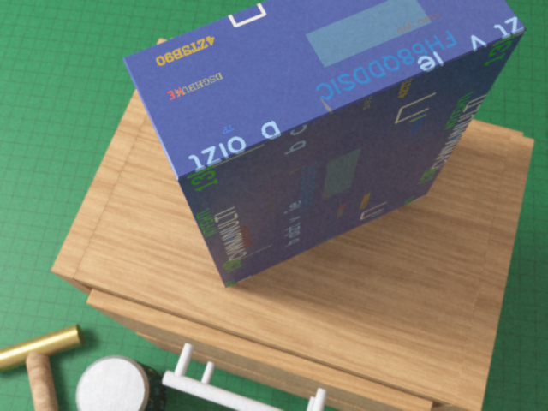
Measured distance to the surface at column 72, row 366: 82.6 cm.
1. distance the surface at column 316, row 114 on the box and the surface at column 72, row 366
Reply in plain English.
68.1 cm
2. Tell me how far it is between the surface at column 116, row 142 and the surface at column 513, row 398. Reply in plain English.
62.4 cm
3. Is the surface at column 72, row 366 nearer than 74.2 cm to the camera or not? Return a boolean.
false
